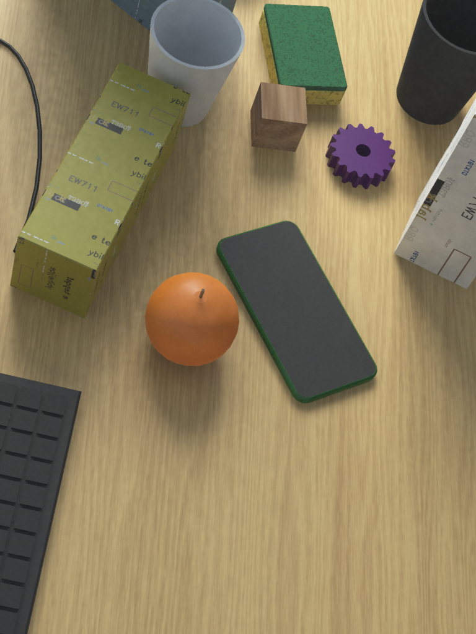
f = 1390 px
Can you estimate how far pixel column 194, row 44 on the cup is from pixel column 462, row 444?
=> 16.3 inches.
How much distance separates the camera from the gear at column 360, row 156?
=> 48.2 inches.
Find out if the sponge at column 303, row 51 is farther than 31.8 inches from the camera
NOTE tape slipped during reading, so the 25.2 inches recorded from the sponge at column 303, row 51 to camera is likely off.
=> Yes.
